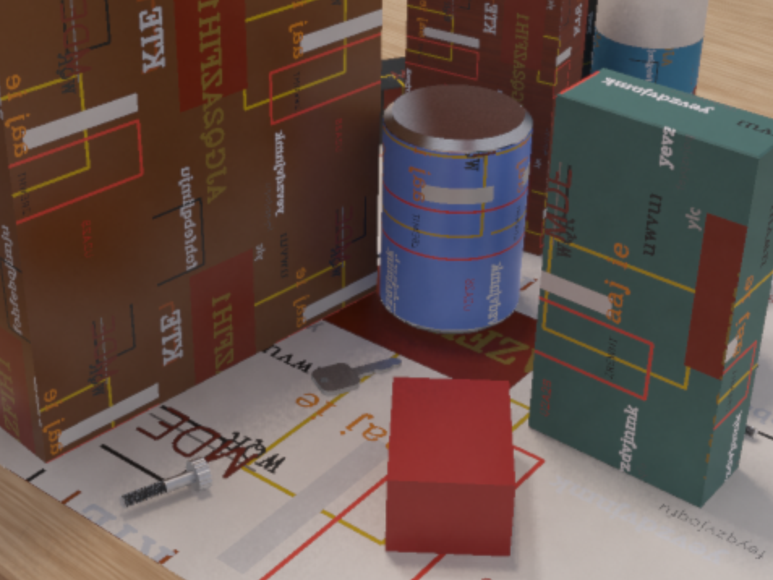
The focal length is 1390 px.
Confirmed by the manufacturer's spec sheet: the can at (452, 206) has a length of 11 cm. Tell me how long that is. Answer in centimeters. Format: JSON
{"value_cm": 11}

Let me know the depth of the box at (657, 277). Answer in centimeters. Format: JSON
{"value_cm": 49.2}

